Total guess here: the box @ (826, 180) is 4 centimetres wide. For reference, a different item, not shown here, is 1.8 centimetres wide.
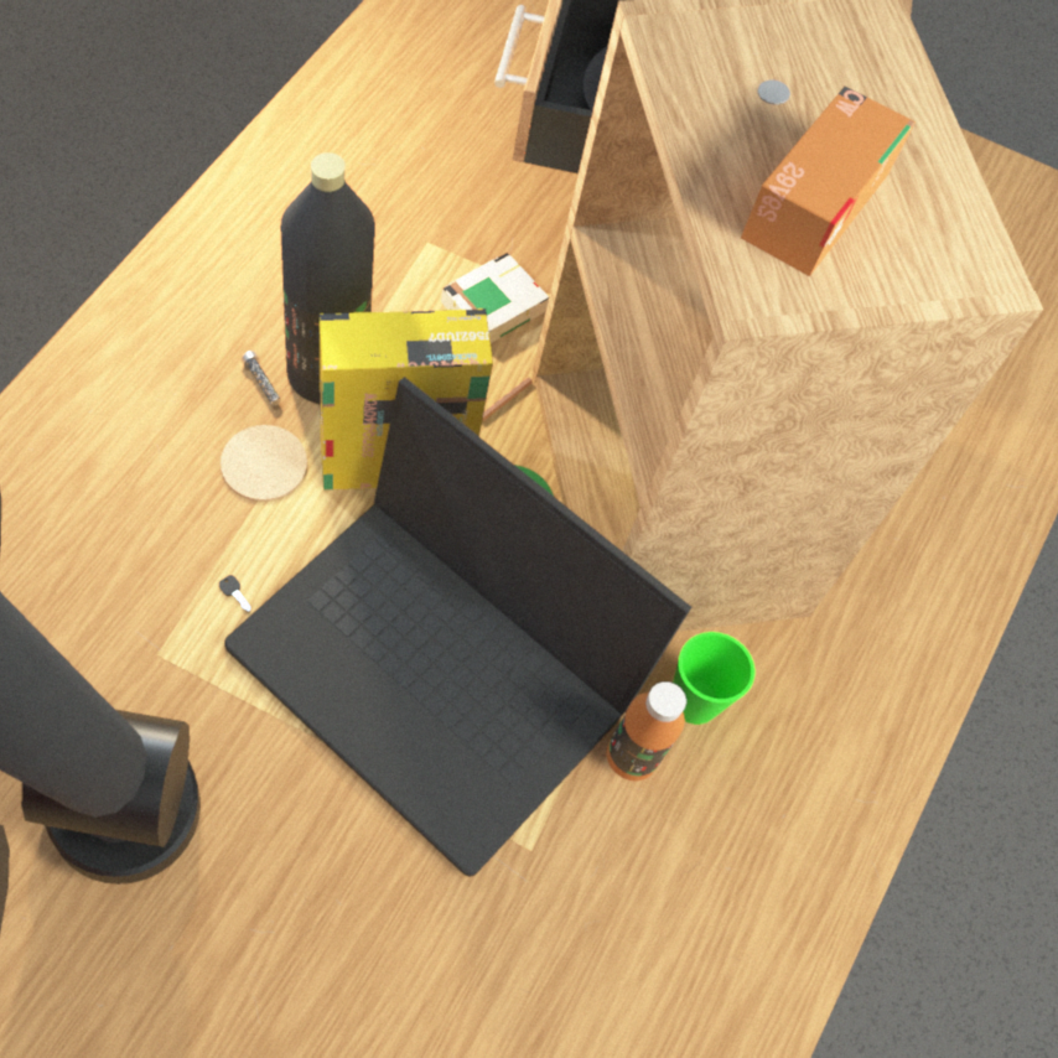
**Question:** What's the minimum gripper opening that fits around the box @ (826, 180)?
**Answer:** 5.9 centimetres

